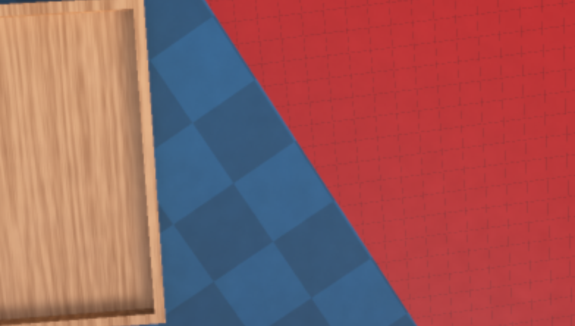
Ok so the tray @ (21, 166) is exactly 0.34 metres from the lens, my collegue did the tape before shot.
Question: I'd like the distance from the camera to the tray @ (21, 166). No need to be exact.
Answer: 0.34 metres

